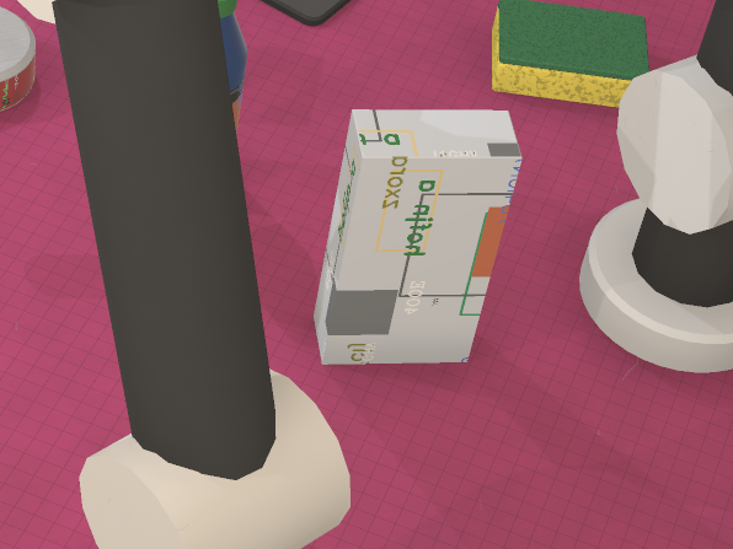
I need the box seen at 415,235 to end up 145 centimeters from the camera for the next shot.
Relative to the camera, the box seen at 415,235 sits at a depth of 123 centimeters.
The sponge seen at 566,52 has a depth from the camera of 149 centimeters.
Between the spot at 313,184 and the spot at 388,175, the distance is 23 centimeters.
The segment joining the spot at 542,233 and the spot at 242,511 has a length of 45 centimeters.
